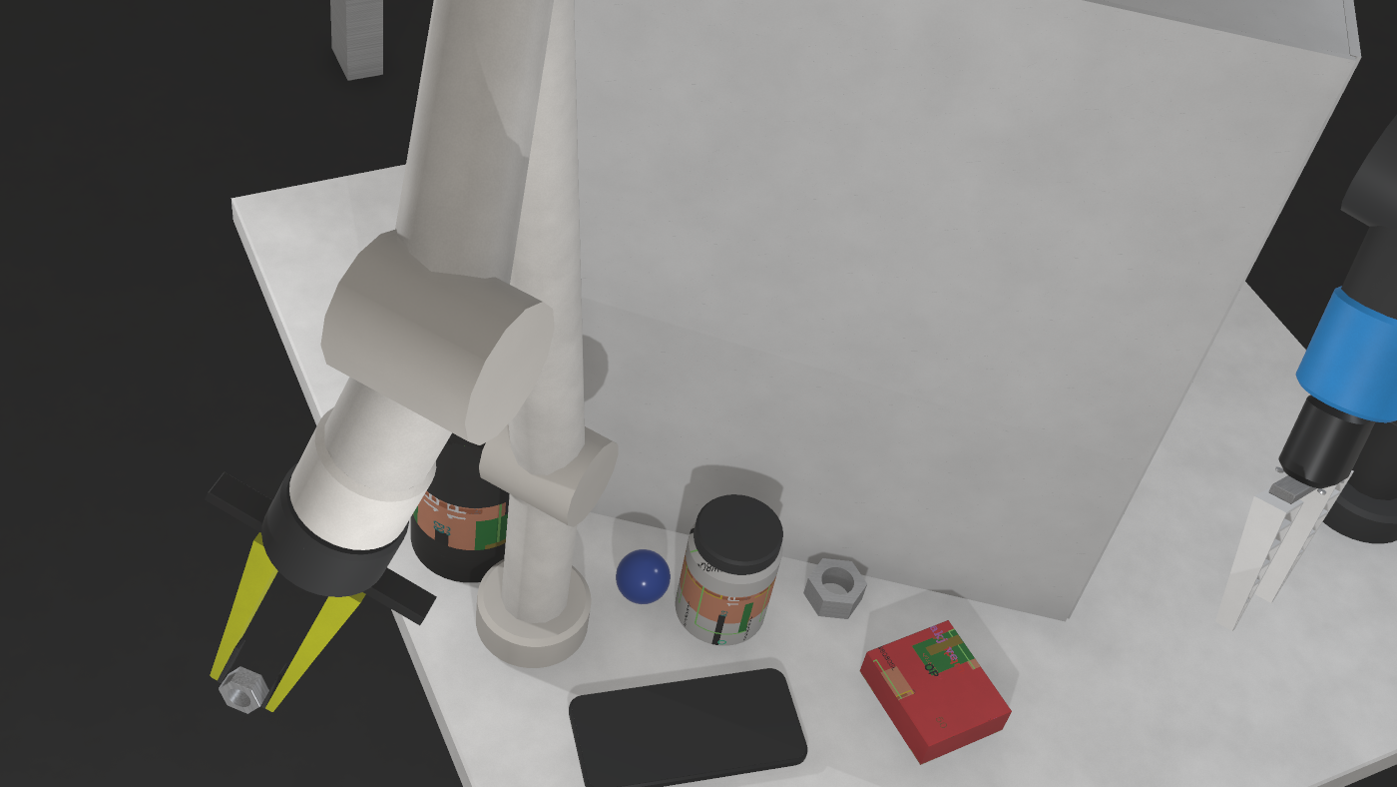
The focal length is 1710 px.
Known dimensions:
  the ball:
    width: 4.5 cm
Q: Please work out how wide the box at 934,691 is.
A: 8.8 cm
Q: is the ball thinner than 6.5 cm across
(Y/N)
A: Y
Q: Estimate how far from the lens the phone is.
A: 136.7 cm
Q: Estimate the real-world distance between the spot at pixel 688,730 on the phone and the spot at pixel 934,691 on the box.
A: 20.5 cm
